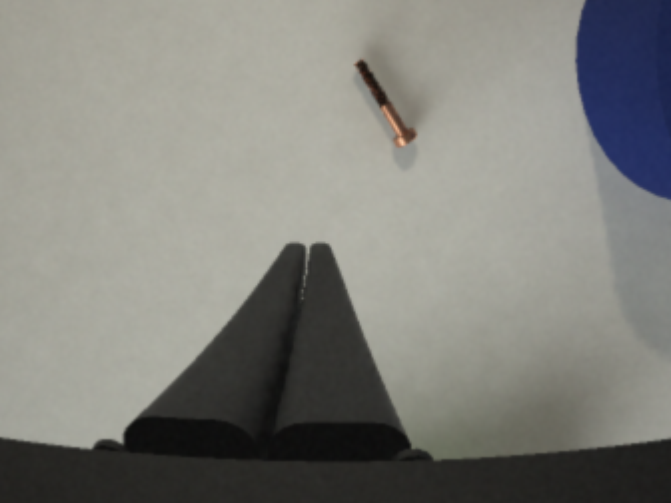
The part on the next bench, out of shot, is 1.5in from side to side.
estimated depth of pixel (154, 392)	8.3in
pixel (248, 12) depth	7.2in
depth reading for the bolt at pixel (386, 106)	7.4in
